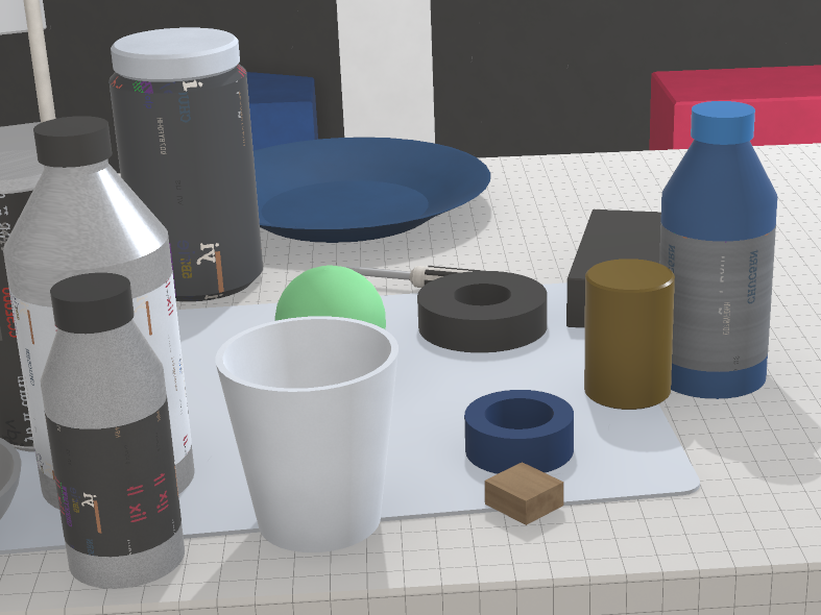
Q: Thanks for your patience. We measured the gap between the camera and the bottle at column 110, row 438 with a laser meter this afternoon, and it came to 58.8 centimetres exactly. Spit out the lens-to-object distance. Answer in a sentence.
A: That's given as 58.8 centimetres.
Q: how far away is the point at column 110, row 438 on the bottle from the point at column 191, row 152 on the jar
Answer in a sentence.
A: I get 30.2 centimetres.
